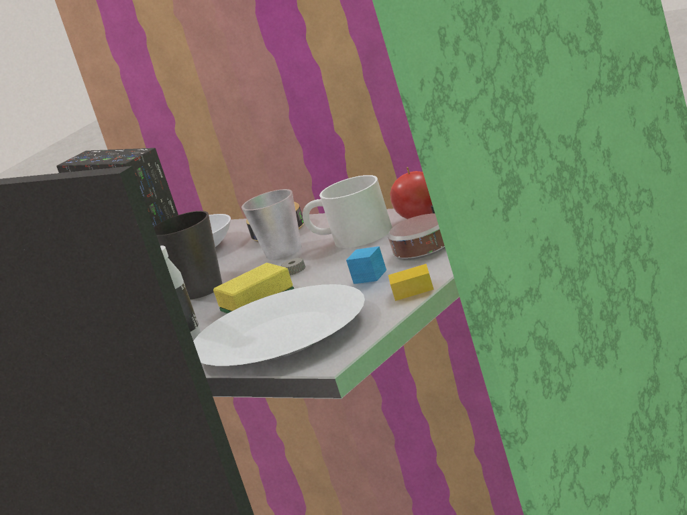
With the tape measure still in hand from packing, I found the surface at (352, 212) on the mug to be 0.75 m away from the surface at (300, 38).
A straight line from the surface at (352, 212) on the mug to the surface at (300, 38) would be 0.75 m long.
